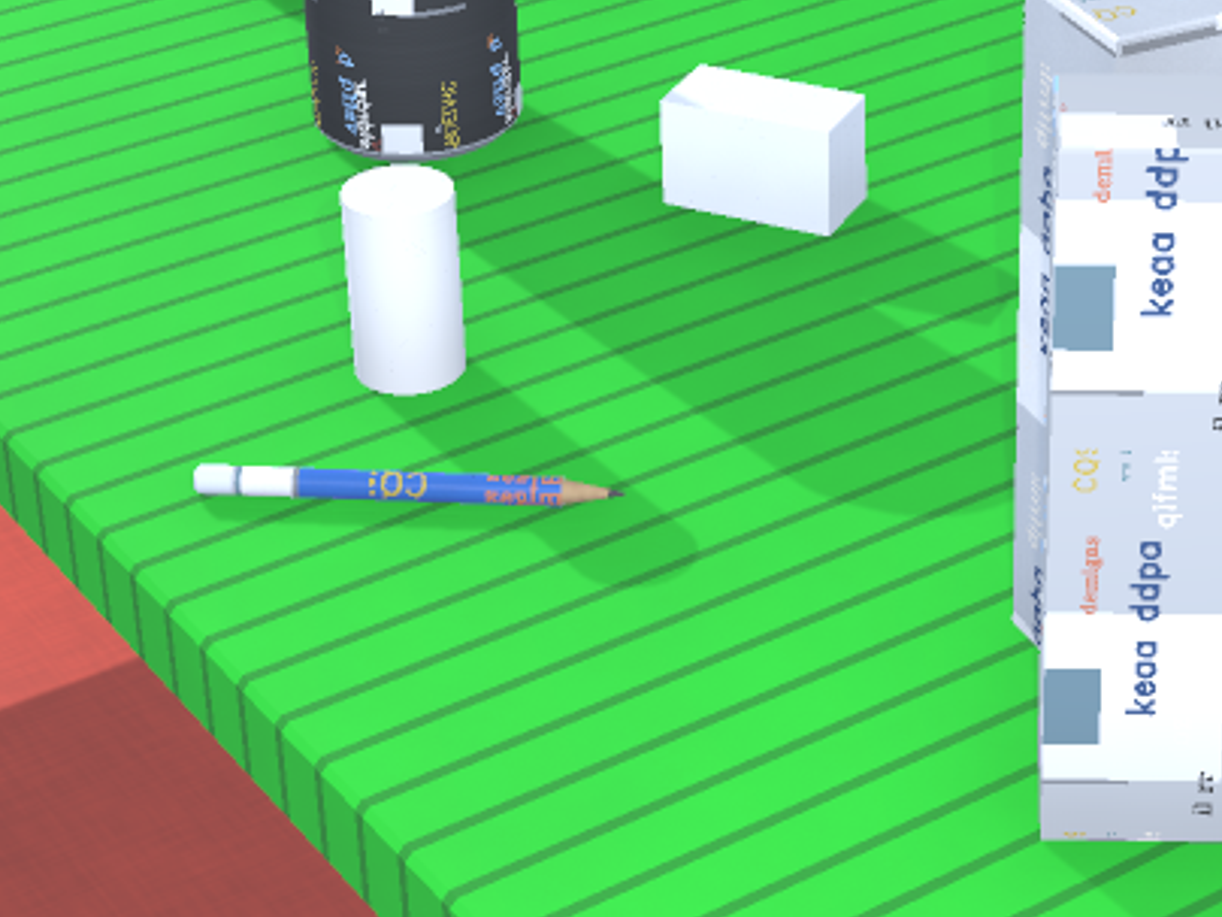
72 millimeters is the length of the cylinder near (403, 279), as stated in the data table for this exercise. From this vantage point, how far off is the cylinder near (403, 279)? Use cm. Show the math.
True span = 7.2 cm (your figure)
Edges: (395, 168), (413, 391)
Apparent span = sqrt((413 - 395)^2 + (391 - 168)^2) = 224 px
Focal length ≈ 3410 px
Distance from the camera = focal length * true span / apparent span = 3410 * 7.2 / 224 = 109.6 cm
